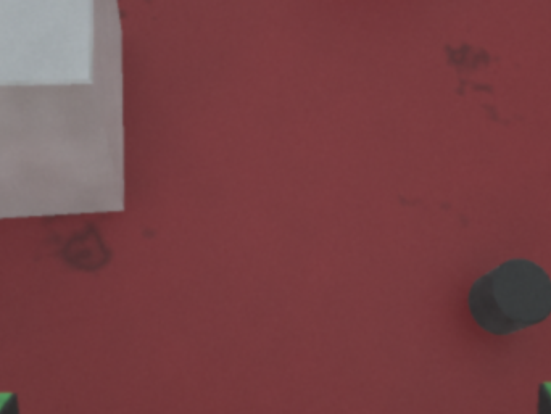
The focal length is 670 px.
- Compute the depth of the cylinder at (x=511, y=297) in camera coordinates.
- 213 mm
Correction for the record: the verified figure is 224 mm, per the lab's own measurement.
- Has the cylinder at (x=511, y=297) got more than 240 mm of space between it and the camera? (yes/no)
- no
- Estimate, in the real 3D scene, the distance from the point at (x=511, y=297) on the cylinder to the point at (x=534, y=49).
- 127 mm
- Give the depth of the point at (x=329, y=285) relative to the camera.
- 243 mm
